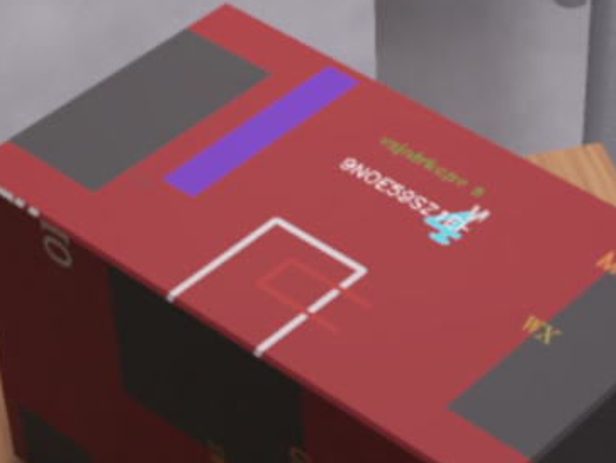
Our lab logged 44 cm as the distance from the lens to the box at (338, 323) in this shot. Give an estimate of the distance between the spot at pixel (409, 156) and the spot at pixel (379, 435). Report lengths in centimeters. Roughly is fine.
8

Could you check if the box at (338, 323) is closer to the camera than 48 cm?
Yes.

